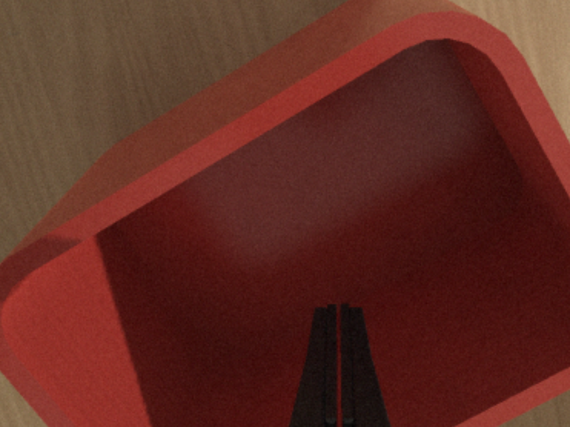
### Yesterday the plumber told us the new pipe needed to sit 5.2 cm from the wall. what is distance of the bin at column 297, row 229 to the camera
Approx. 21.3 cm.

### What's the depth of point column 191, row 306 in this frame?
Approx. 22.4 cm.

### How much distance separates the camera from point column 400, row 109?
Approx. 19.9 cm.

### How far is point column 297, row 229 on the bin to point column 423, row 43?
Approx. 6.4 cm.

